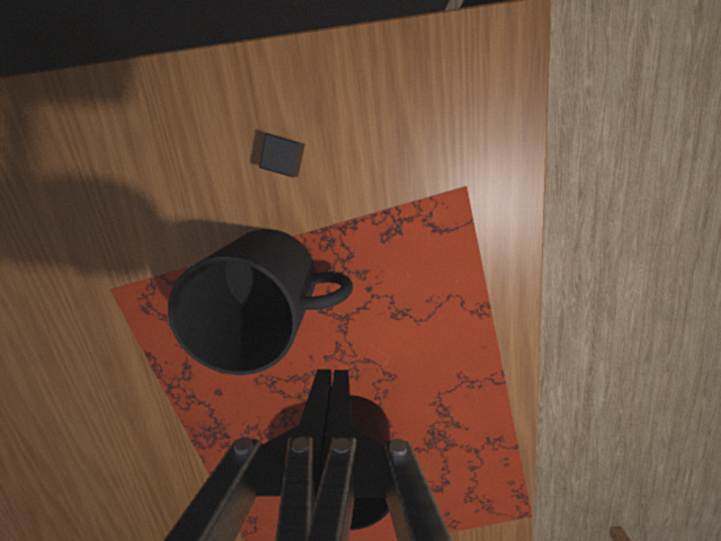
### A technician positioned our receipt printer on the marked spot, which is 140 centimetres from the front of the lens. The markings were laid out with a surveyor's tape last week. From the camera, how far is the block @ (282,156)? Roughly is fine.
27 centimetres

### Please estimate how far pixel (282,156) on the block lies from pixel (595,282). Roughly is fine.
115 centimetres

